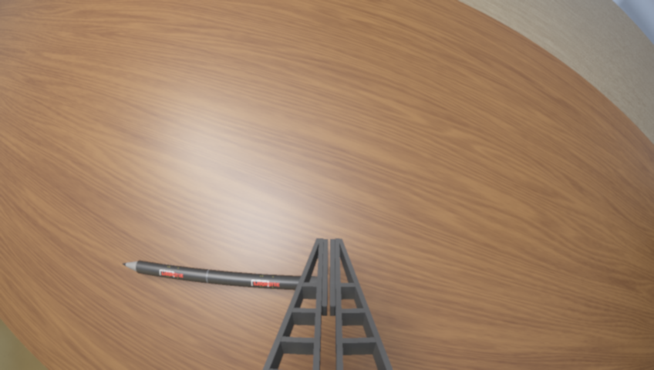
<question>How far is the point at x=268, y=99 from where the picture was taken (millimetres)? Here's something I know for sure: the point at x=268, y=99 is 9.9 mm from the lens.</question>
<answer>It looks closer to 220 mm, so I'd double-check that 9.9 mm.</answer>
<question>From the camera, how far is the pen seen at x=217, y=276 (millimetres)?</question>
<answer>About 172 mm.</answer>
